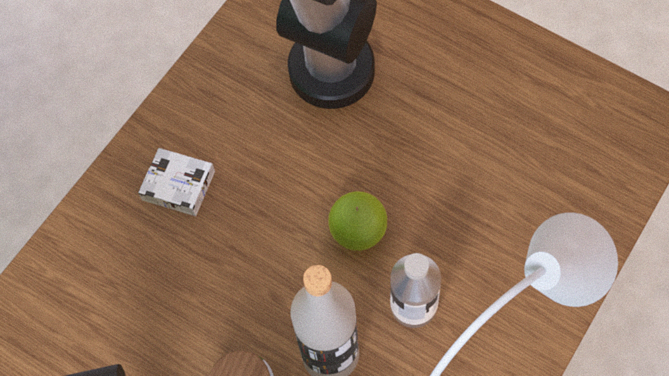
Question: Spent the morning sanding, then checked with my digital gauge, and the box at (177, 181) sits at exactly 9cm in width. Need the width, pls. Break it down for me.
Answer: True span = 9.0 cm (your figure)
So the width is 9.0 cm.
